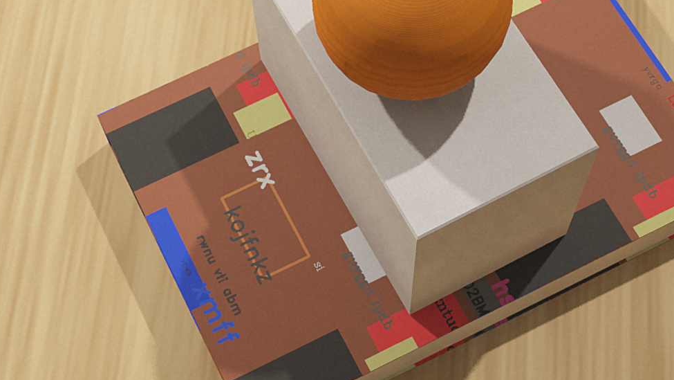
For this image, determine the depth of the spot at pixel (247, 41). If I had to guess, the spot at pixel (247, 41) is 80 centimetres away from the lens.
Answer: 60.8 centimetres
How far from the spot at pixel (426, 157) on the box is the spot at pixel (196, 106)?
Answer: 14.2 centimetres
